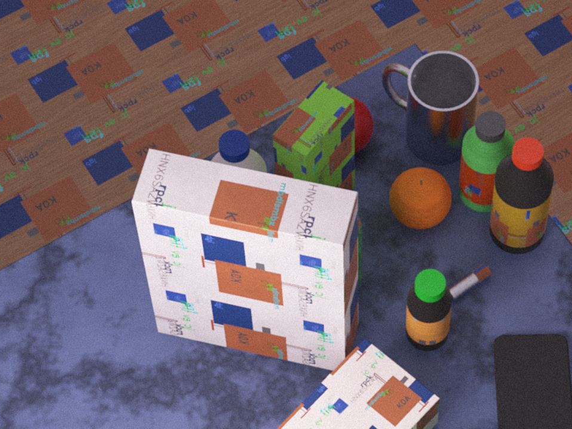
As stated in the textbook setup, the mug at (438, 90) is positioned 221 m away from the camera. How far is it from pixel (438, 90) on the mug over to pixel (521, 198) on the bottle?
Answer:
21cm.
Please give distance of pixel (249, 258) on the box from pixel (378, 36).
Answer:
152cm.
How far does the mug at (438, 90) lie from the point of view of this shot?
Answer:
It looks closer to 221cm, so I'd double-check that 221 m.
